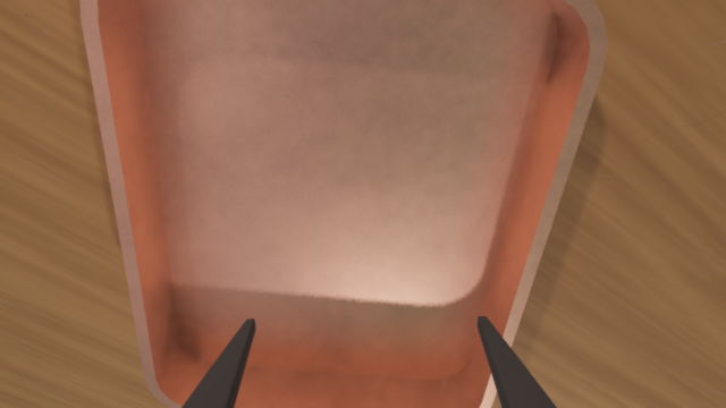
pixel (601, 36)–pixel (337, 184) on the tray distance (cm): 11
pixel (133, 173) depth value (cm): 19
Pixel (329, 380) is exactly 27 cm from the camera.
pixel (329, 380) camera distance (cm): 27
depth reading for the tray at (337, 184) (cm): 22
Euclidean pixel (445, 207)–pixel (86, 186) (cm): 17
